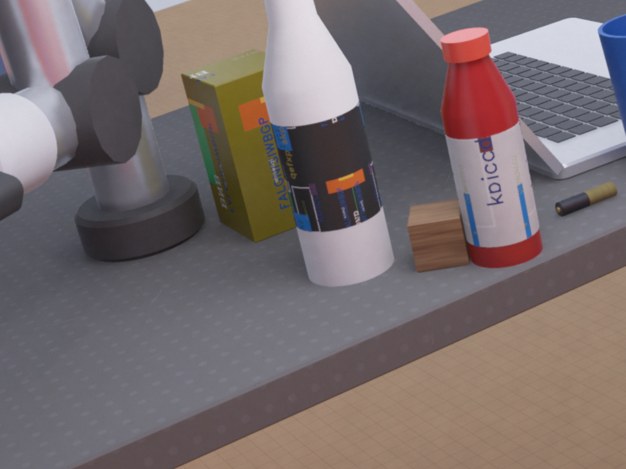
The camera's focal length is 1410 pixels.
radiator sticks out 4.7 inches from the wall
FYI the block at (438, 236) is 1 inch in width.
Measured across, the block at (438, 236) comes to 1 inch.
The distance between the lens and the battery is 27.2 inches.
